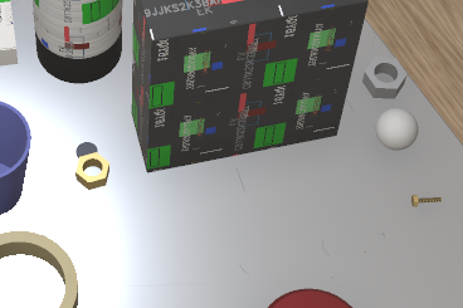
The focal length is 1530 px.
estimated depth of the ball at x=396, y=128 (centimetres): 128
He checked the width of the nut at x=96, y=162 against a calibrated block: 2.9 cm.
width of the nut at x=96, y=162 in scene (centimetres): 2.9
